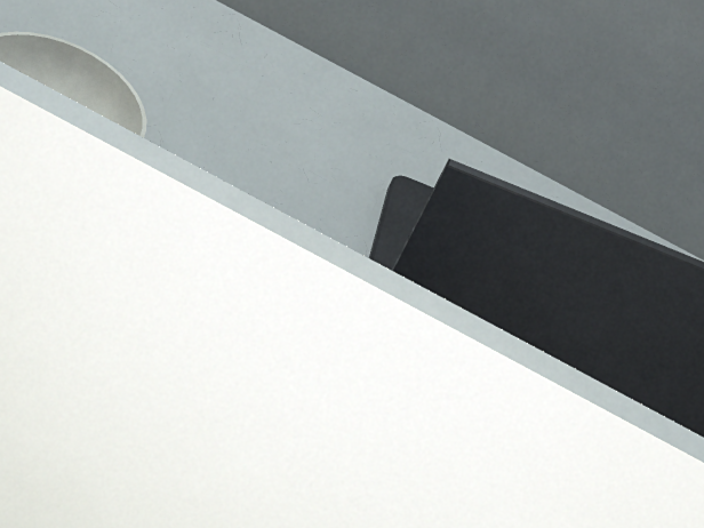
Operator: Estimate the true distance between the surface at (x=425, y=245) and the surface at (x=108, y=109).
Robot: Around 0.31m, point to point.
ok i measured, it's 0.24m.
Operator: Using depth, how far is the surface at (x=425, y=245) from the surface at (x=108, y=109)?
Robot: From what you told me, 0.24m.
